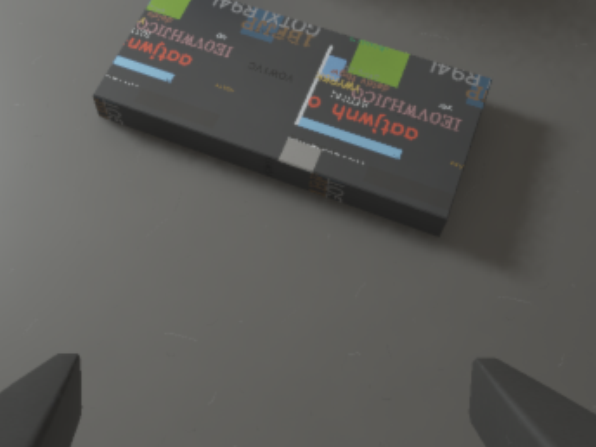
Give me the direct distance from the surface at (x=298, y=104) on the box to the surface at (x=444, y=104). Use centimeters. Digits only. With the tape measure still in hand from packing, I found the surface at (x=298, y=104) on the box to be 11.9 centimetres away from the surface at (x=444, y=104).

11.9

